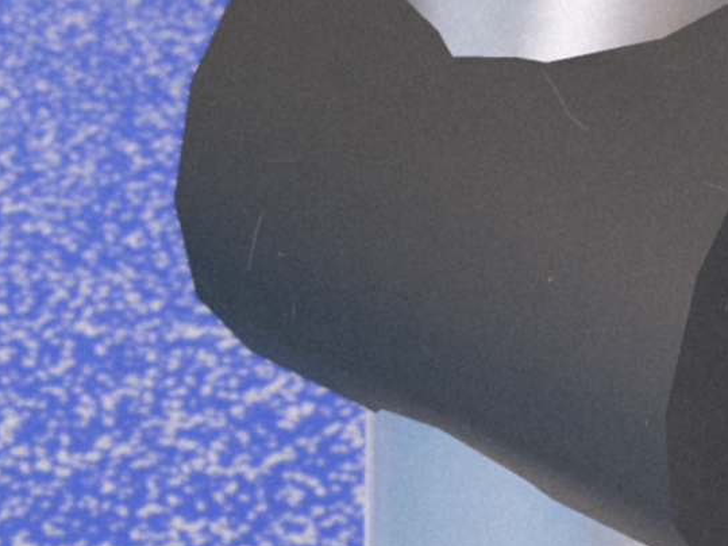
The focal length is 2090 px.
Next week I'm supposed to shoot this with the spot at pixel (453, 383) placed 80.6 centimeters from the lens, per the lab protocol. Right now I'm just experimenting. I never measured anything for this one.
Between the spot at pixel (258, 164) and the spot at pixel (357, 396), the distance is 4.7 centimeters.
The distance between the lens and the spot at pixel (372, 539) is 38.3 centimeters.
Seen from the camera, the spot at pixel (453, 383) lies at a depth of 32.8 centimeters.
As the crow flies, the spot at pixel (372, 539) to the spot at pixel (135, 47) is 251.6 centimeters.
